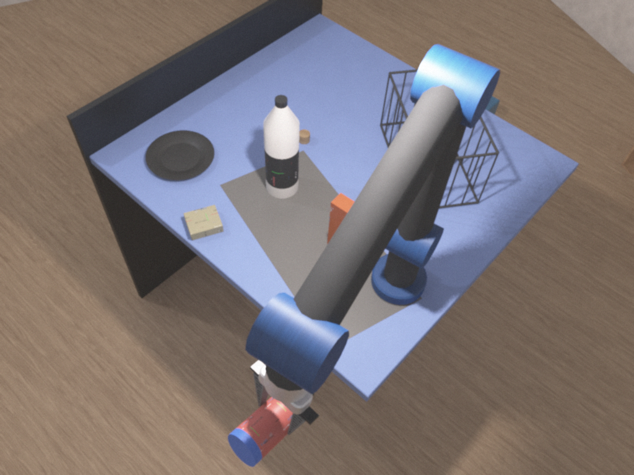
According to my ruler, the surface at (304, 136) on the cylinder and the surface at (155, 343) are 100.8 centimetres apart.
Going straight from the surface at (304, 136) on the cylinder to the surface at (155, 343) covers 100.8 centimetres.
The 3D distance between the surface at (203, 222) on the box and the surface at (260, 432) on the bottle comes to 69.4 centimetres.
